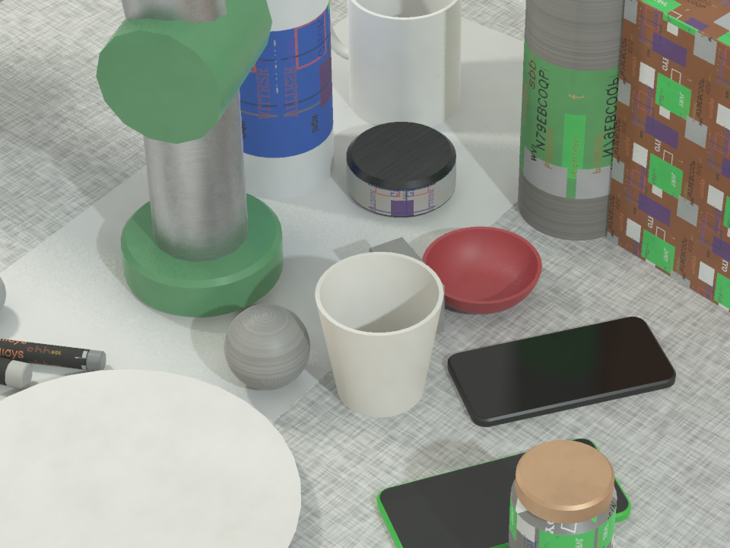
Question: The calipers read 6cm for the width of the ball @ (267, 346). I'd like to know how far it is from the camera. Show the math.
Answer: True span = 6.0 cm (given)
Edge pixels: (236, 377), (297, 316)
Span in pixels = sqrt((297 - 236)**2 + (377 - 316)**2) = 86 px
Focal length ~ 2100 px
Depth = focal length * true span / span in pixels = 2100 * 6.0 / 86 = 146.5 cm
